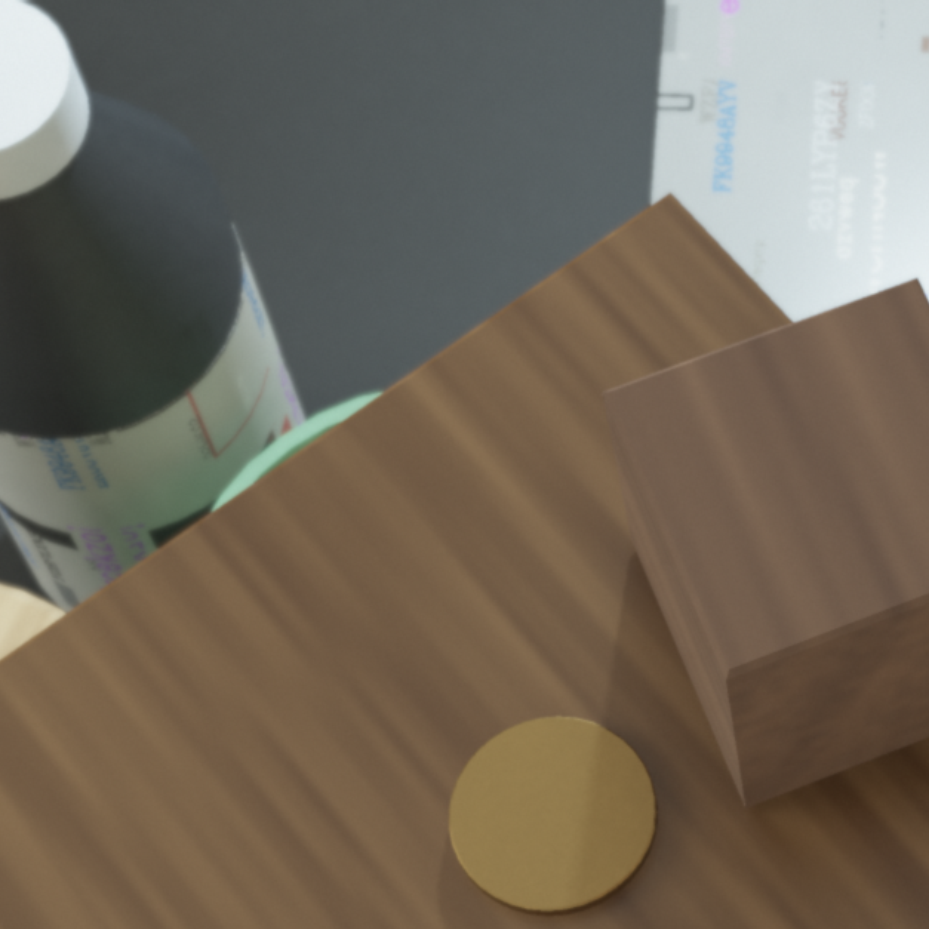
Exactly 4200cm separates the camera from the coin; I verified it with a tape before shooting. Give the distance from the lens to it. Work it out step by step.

4200cm can't be right, so I'll go by the picture.
True size ≈ 2.0 cm
Endpoints: (449, 816), (657, 816)
Size in the image = 657 - 449 = 208 px
Focal length ≈ 3370 px
Distance from the camera = focal length * true size / size in the image = 3370 * 2.0 / 208 = 32.4 cm
